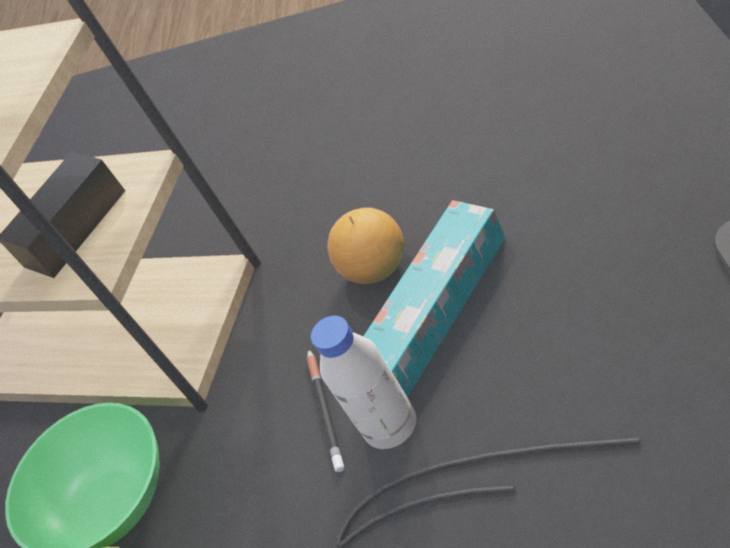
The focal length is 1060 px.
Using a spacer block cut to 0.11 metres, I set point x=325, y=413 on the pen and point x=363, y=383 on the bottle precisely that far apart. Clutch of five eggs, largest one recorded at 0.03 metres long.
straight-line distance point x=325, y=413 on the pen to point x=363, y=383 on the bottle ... 0.11 metres
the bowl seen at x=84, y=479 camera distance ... 0.94 metres
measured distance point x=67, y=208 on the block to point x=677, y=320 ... 0.5 metres
